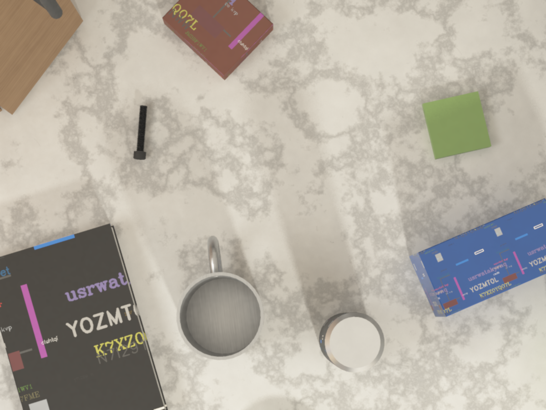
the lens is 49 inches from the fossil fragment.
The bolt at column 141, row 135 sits 48.8 inches from the camera.
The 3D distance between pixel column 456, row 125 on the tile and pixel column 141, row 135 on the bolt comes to 12.4 inches.
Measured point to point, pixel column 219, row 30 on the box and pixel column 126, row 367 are 13.5 inches apart.
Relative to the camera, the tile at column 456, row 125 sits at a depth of 48.9 inches.
